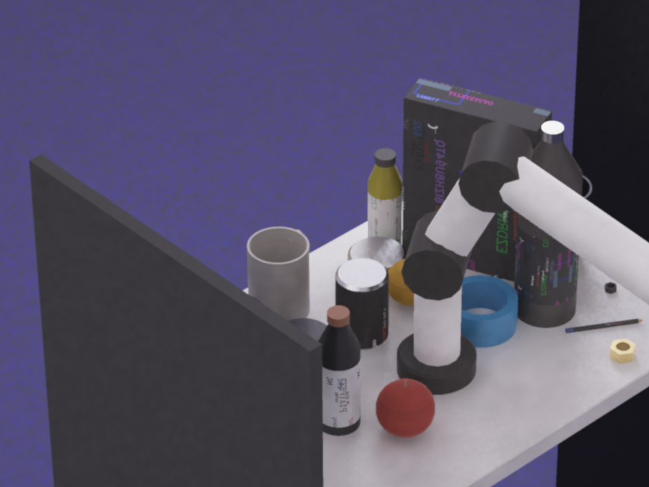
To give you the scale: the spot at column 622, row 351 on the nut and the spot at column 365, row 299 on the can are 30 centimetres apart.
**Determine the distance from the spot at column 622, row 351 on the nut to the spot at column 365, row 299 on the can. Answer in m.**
Using the given value, 0.3 meters.

